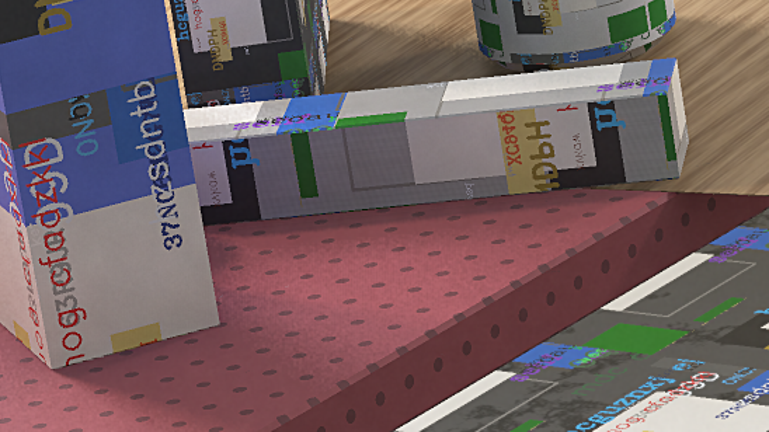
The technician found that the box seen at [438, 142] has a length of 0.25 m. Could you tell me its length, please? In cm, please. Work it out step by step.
Physical size ≈ 25.0 cm (your figure)
No estimate is needed, so the answer is 25.0 cm.
